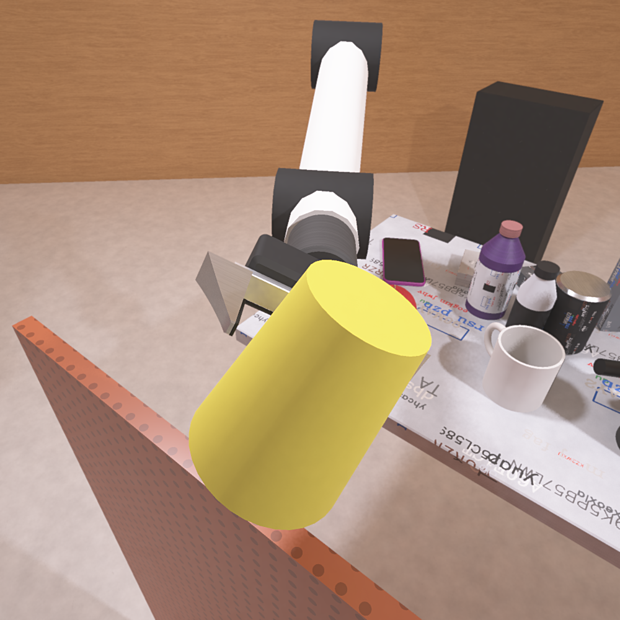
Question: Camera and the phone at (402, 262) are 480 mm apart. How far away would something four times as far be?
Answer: 1920 mm.

